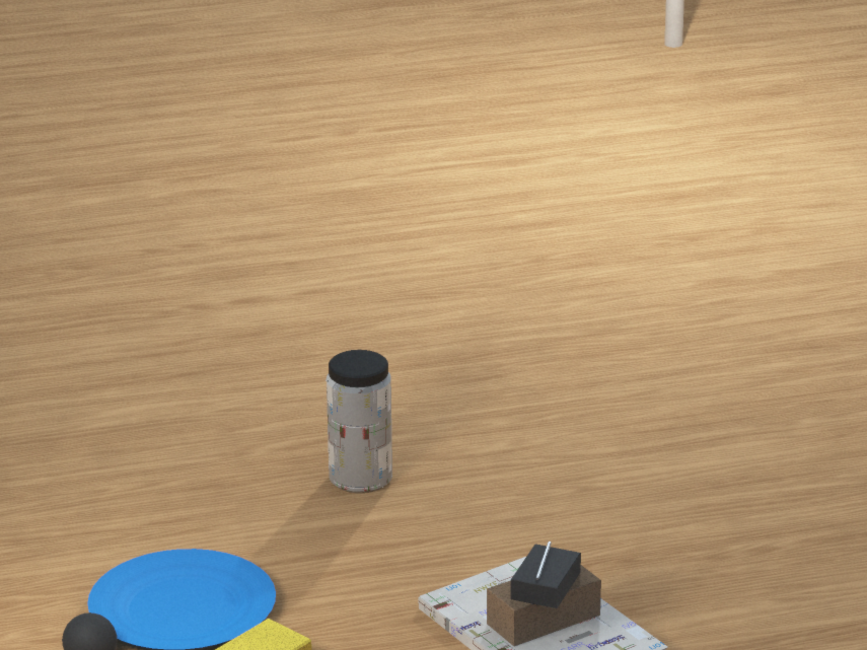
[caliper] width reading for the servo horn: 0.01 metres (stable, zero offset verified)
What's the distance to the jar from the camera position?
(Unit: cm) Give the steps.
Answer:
Real size ~ 7.1 cm
Opposite edges: (328, 422), (391, 421)
Apparent size = sqrt((391 - 328)**2 + (422 - 421)**2) = 63 px
Focal length ~ 2910 px
Depth = focal length * real size / apparent size = 2910 * 7.1 / 63 = 328.0 cm
